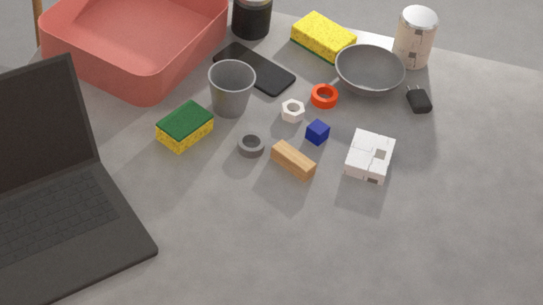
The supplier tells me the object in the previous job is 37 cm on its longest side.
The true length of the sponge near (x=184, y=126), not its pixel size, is 10 cm.
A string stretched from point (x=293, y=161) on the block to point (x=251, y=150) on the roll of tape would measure 8 cm.
